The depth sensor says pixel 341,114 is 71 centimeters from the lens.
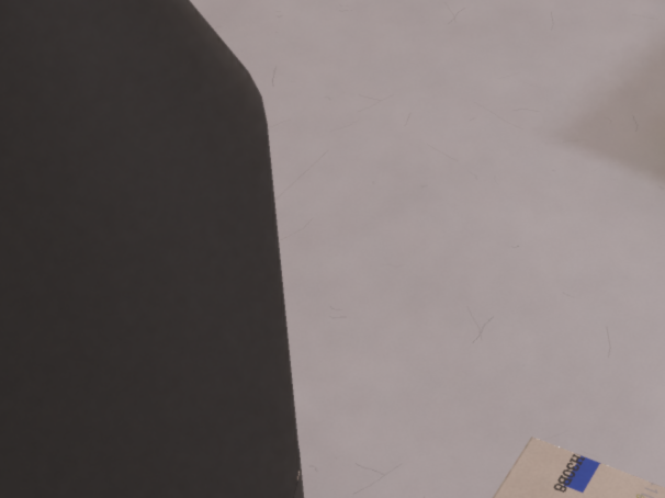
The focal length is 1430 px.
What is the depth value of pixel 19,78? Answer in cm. 21 centimeters
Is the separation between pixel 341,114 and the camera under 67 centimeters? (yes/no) No
